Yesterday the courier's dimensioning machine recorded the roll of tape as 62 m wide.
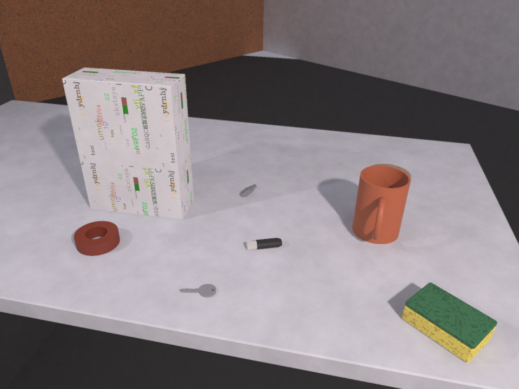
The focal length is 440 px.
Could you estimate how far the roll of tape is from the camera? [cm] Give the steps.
62 m can't be right, so I'll go by the picture.
Actual span: about 6.2 cm
Edges: (75, 243), (118, 232)
Apparent span = sqrt((118 - 75)^2 + (243 - 232)^2) = 44 px
Depth = focal length * actual span / apparent span = 440 * 6.2 / 44 = 62.0 cm
